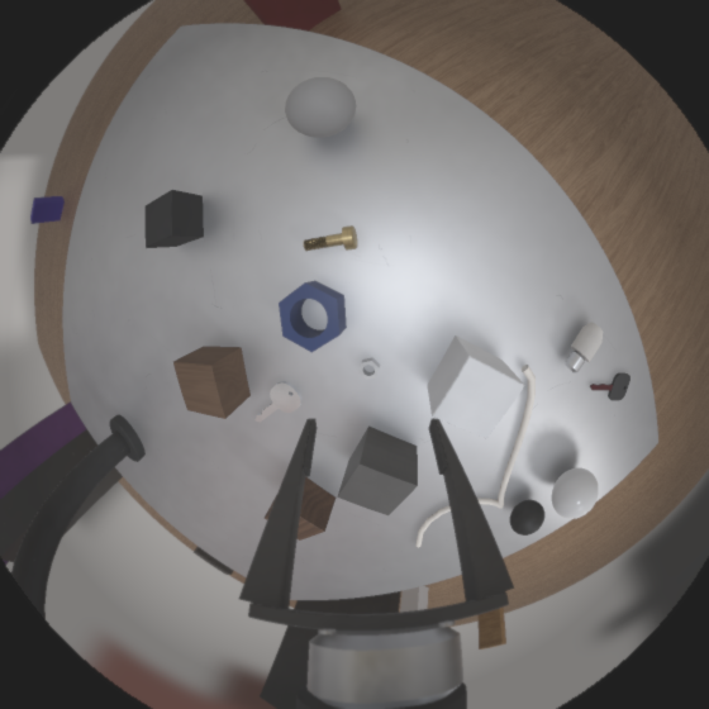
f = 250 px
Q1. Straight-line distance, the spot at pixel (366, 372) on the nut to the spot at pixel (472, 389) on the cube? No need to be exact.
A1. Just about 8 centimetres.

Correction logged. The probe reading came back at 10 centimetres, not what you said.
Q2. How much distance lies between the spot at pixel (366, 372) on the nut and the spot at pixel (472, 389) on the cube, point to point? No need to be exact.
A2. 10 centimetres

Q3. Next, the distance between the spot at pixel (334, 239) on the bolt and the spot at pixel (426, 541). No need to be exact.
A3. Straight line: 44 centimetres.

